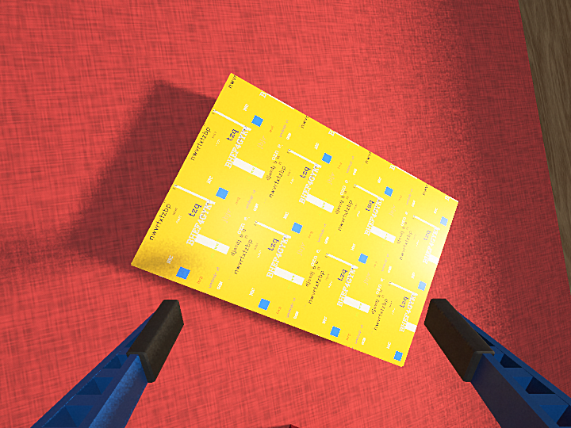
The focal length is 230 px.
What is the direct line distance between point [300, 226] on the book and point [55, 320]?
About 171 mm

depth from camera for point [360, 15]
About 210 mm

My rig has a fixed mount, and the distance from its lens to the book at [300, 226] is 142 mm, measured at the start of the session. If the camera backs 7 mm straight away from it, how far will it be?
149 mm

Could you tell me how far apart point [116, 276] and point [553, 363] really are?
About 393 mm

